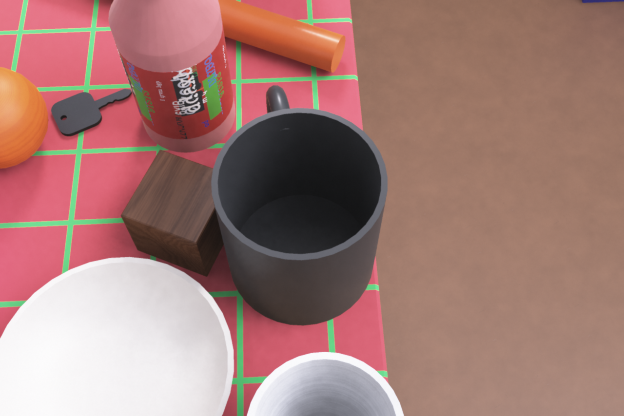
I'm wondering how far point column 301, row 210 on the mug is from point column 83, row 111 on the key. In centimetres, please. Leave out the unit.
15.6
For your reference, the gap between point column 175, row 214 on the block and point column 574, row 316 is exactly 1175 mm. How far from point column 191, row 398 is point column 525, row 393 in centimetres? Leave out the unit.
107.4
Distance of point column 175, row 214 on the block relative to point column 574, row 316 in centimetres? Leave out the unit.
117.5
